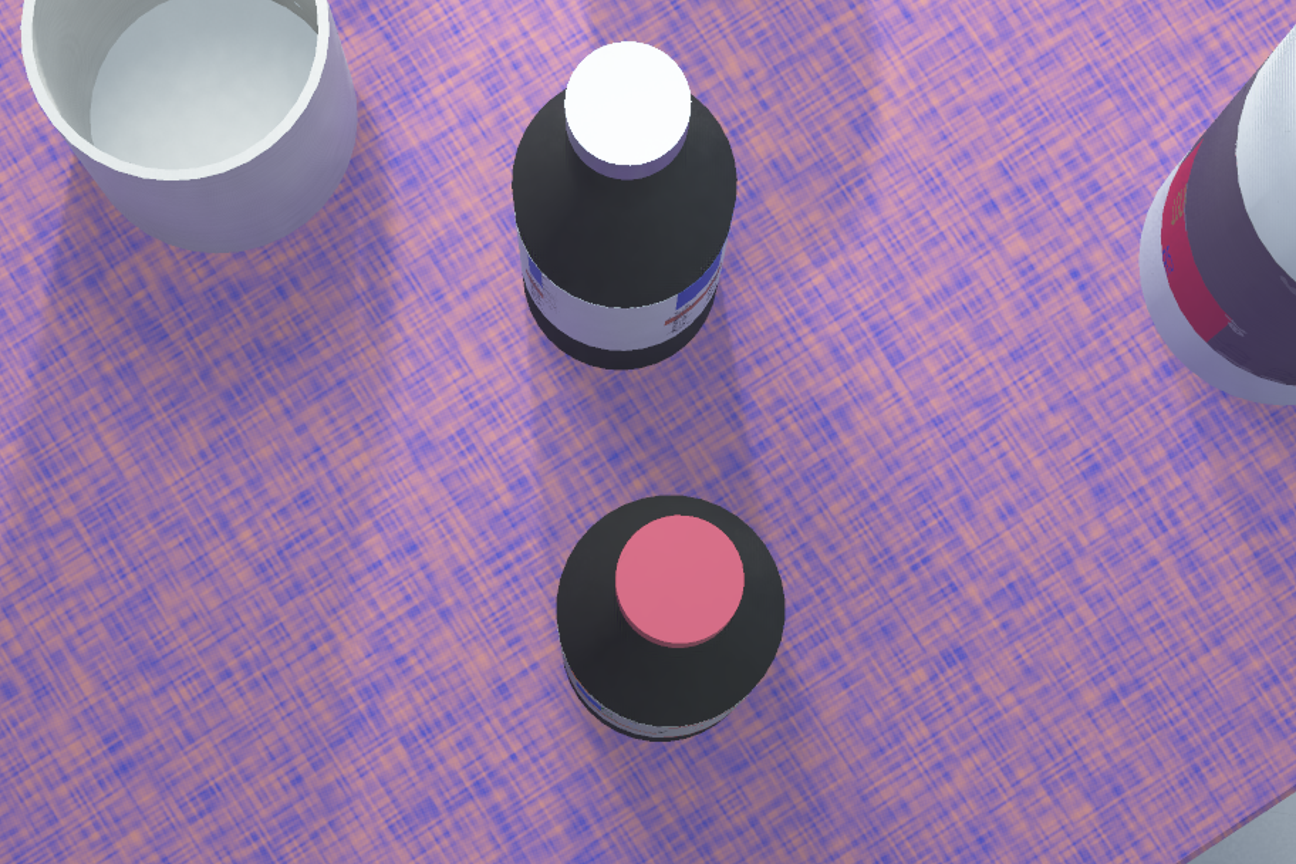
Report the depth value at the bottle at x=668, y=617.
roughly 76.7 centimeters
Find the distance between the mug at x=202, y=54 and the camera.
roughly 101.6 centimeters
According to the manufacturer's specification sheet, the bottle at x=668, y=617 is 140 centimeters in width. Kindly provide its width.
140 centimeters can't be right. It looks like about 5.9 centimeters.
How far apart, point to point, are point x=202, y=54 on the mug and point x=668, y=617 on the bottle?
roughly 32.7 centimeters
